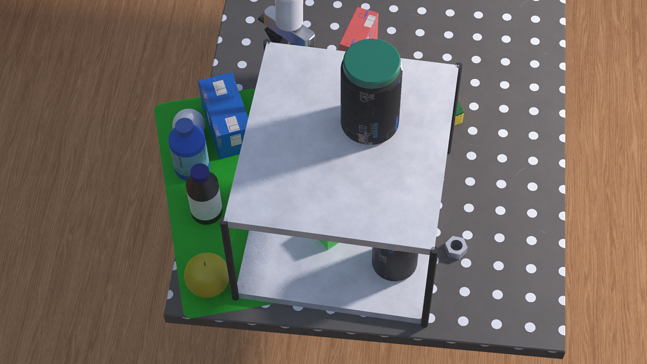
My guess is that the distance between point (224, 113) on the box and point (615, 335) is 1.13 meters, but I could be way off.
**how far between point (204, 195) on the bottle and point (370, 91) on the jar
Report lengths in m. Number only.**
0.39

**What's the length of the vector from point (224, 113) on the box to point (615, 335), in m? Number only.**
1.16

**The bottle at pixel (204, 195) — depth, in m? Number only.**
1.96

